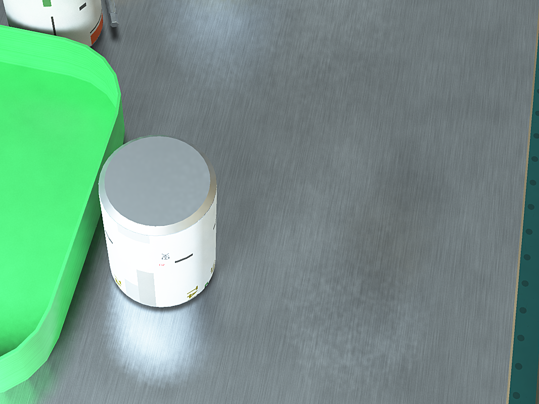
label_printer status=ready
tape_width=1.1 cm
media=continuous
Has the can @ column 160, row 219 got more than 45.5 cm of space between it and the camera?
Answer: Yep.
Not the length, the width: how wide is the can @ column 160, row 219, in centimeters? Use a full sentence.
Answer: The width across the can @ column 160, row 219 works out to 7.2 cm.
